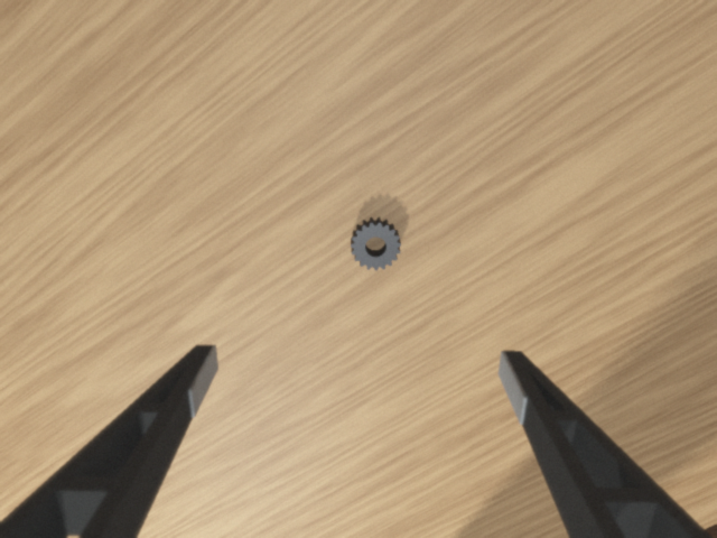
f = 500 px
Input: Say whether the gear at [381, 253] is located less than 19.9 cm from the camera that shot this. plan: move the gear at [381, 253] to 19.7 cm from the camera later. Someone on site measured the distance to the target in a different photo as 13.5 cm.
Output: no
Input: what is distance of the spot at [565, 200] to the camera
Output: 23.9 cm
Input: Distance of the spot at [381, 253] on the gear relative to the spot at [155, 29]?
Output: 13.8 cm
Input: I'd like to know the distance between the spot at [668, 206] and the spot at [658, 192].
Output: 0.9 cm
